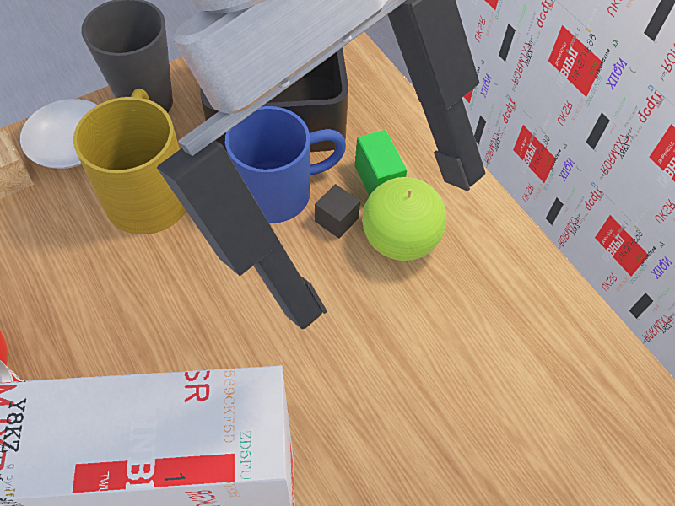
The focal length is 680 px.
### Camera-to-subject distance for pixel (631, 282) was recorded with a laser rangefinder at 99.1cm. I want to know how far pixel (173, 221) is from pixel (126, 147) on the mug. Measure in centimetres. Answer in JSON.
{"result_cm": 9.5}

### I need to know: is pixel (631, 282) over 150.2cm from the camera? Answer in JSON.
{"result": false}

